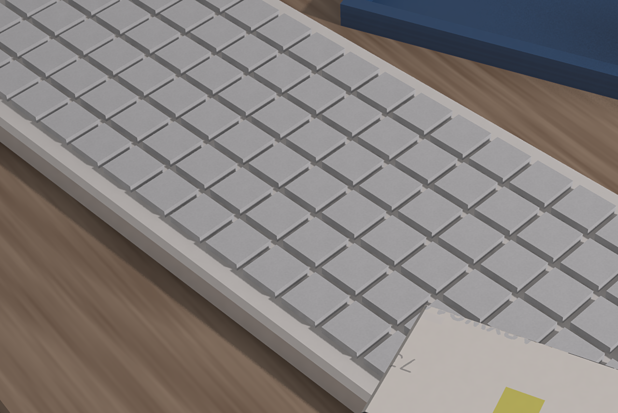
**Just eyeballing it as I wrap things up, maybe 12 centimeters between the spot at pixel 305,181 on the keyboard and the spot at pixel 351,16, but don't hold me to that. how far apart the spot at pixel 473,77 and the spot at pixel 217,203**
around 13.4 centimeters

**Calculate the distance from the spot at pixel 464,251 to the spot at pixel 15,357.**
around 15.6 centimeters

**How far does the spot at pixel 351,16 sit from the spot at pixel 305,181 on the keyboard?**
around 11.5 centimeters

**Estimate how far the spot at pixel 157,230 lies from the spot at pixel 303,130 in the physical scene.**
around 7.1 centimeters

